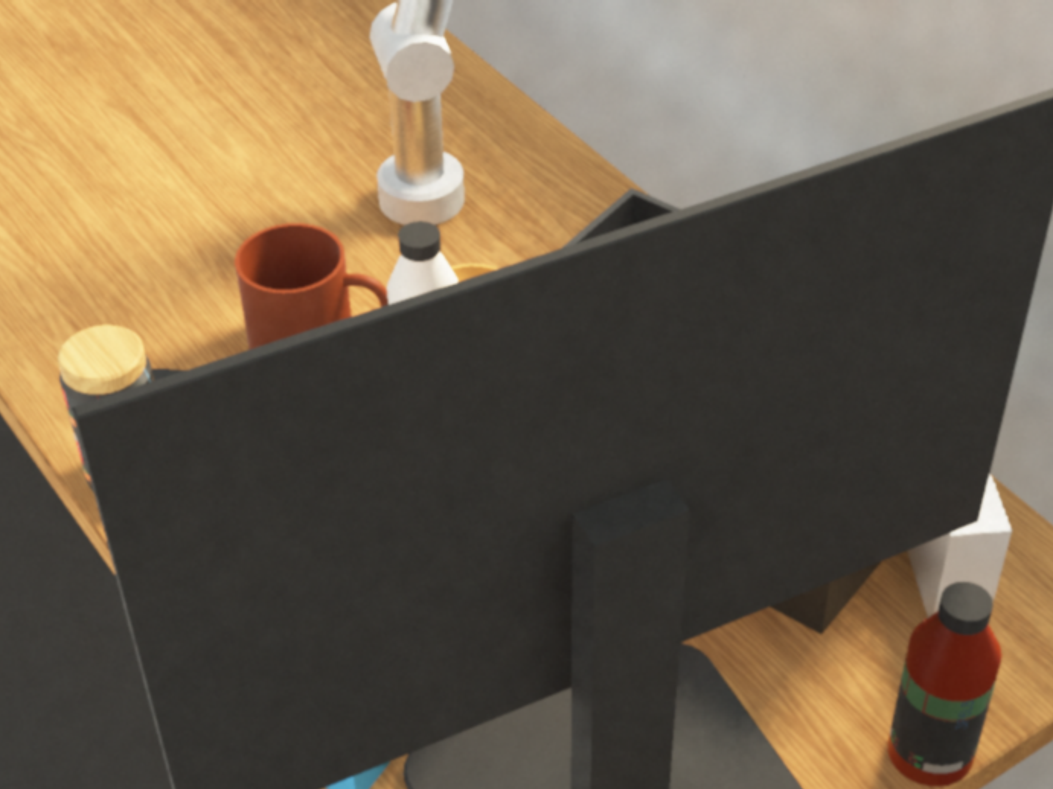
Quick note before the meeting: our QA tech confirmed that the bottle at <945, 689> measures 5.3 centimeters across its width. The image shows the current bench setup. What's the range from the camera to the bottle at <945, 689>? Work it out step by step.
Physical span = 5.3 cm (as stated)
Edge pixels: (902, 672), (991, 694)
Span in the image = √((991 - 902)² + (694 - 672)²) = 92 px
Focal length ≈ 1830 px
Distance from the camera = focal length × physical span / span in the image = 1830 × 5.3 / 92 = 105.4 cm
